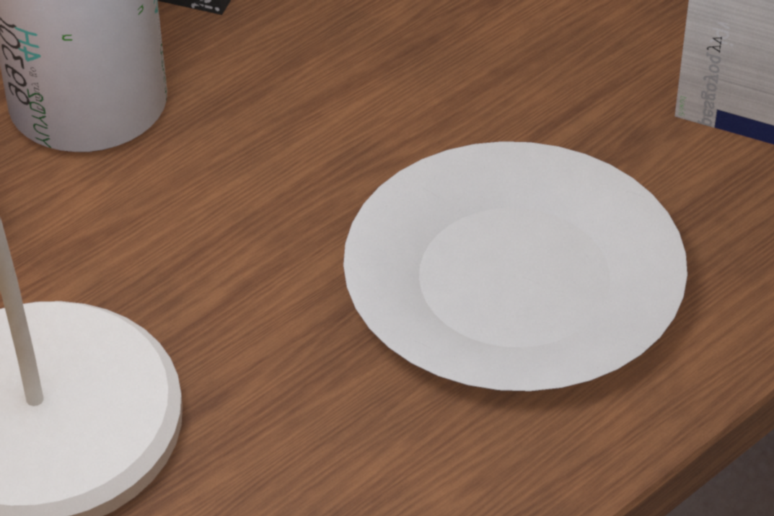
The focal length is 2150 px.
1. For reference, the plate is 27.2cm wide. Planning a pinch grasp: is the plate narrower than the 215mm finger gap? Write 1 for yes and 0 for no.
0
